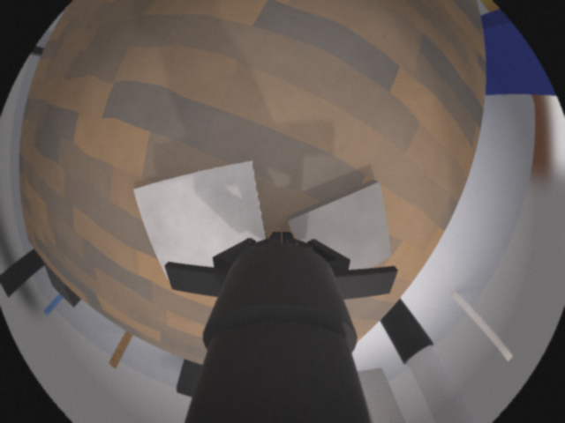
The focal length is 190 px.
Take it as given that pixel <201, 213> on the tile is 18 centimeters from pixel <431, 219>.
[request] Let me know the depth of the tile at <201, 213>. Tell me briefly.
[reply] Depth: 10.6 centimeters.
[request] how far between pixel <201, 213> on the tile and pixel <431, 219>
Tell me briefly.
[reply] 18 centimeters, going by the figure you gave.
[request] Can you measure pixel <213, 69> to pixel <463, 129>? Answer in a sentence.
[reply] It comes to 20.9 centimeters.
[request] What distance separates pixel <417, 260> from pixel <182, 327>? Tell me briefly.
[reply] Straight line: 24.2 centimeters.
